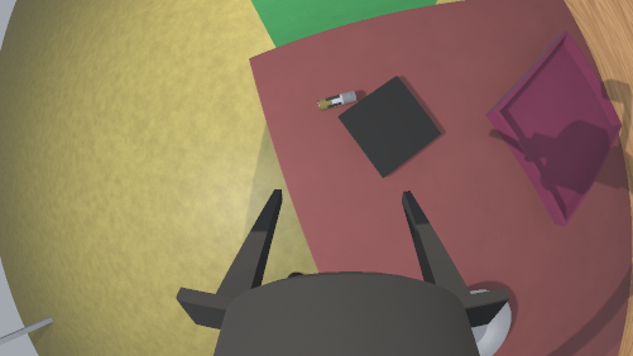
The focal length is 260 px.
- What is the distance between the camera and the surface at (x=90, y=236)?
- 123.4 cm
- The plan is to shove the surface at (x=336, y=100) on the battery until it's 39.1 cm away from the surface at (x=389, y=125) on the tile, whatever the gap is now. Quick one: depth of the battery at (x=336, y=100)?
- 33.1 cm
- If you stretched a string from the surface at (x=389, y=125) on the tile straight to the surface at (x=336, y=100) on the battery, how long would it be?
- 7.7 cm
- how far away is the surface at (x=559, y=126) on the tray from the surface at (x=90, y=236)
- 212.3 cm
